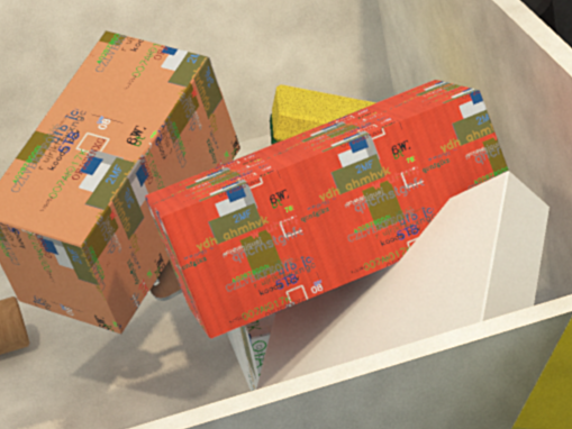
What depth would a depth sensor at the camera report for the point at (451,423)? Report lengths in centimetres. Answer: Close to 91 cm.
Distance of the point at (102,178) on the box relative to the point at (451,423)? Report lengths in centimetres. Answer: 31 cm
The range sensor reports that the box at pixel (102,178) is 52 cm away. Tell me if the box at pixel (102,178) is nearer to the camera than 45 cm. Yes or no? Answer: No.
